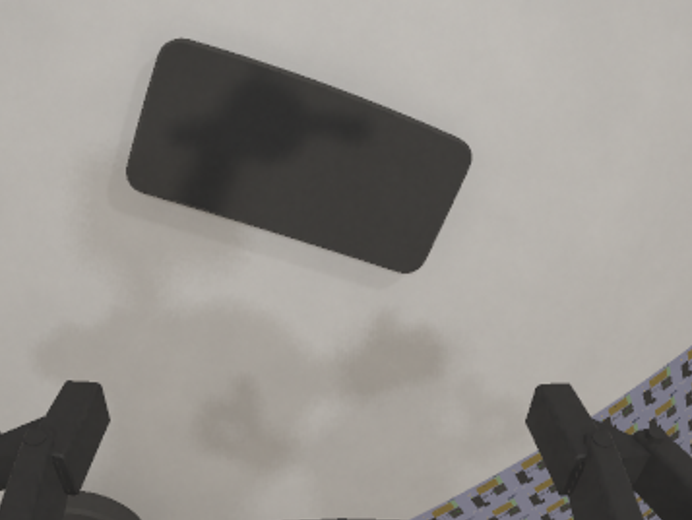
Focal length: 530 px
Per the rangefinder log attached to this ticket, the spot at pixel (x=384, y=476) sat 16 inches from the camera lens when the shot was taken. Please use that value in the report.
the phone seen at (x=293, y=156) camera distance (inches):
11
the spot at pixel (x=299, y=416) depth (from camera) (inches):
14.4
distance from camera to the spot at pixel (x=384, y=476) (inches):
16
